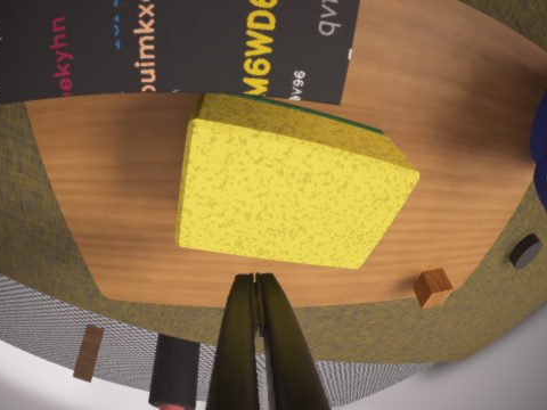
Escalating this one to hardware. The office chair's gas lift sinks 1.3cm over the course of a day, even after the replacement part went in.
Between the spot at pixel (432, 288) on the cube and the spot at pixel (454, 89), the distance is 15cm.
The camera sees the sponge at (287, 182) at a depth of 10cm.
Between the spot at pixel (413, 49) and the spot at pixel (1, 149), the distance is 23cm.
